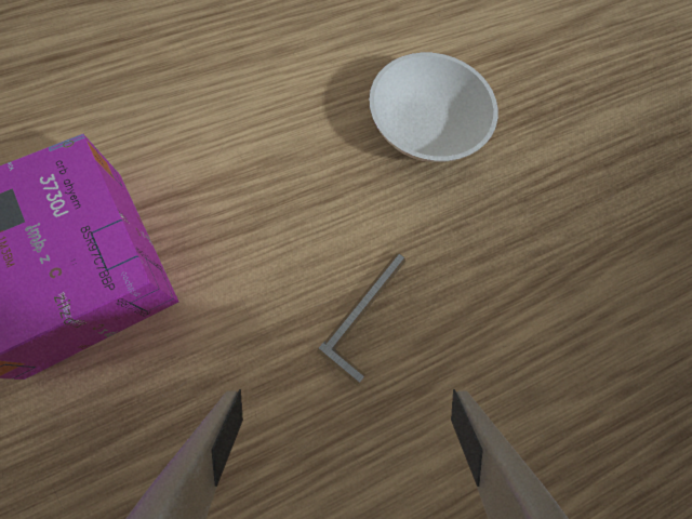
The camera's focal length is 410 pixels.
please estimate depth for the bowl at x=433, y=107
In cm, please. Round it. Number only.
29
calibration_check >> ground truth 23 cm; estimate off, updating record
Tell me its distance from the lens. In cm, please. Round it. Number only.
23
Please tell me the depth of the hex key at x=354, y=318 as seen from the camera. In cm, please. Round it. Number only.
19
